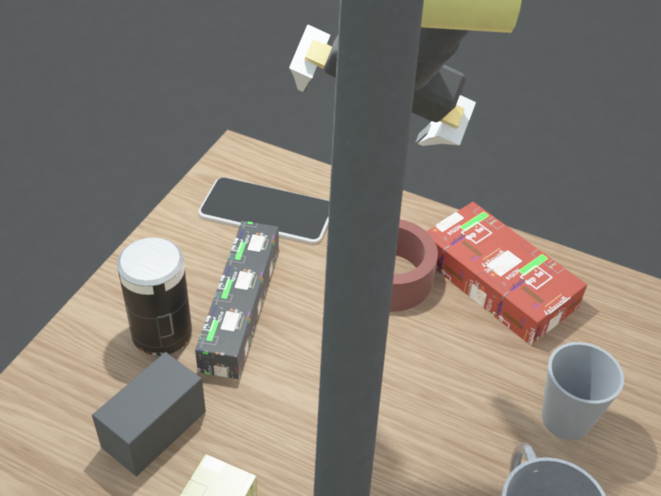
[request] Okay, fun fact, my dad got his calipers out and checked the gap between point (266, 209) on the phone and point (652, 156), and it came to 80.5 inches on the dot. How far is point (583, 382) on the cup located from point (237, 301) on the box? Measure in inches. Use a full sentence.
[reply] A straight line from point (583, 382) on the cup to point (237, 301) on the box would be 16.2 inches long.
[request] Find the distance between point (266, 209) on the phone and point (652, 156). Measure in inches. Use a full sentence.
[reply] The direct distance between point (266, 209) on the phone and point (652, 156) works out to 80.5 inches.
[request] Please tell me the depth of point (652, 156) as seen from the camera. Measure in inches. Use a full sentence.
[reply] The distance between the lens and point (652, 156) is 113 inches.
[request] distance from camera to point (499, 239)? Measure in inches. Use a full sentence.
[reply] The distance between the lens and point (499, 239) is 44.2 inches.
